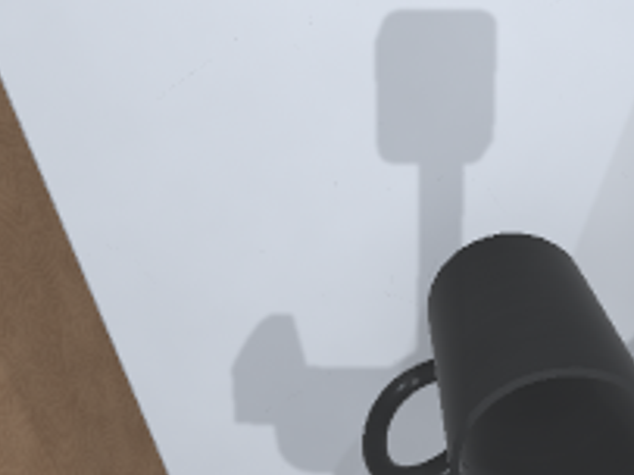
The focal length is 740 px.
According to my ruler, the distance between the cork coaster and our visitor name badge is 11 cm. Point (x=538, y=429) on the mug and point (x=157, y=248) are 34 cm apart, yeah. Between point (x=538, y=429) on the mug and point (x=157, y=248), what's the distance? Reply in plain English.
Straight line: 34 cm.

